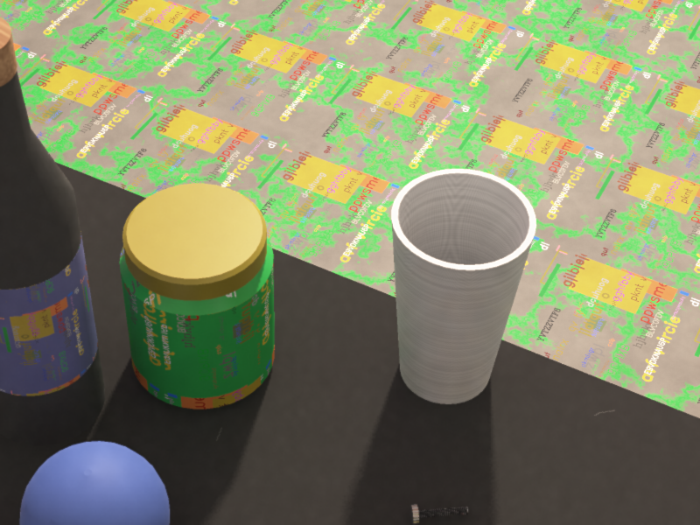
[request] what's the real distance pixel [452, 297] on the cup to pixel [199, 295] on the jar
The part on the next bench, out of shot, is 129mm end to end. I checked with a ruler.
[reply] around 119mm
